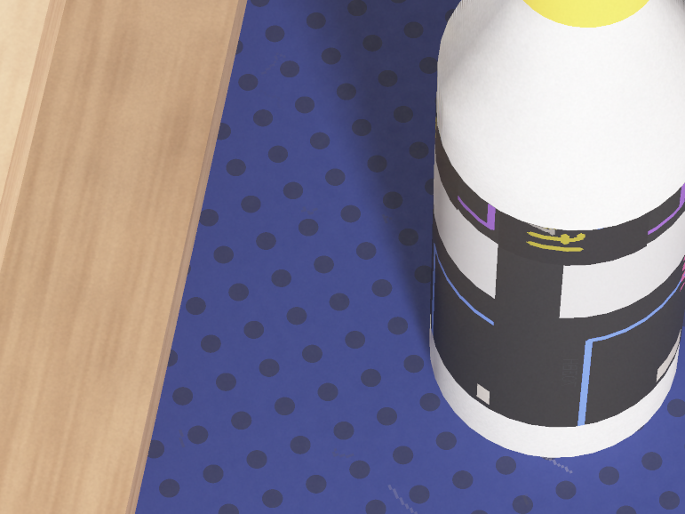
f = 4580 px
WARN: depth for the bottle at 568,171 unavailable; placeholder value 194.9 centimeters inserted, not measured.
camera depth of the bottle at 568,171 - 89.9 centimeters
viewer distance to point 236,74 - 105.5 centimeters
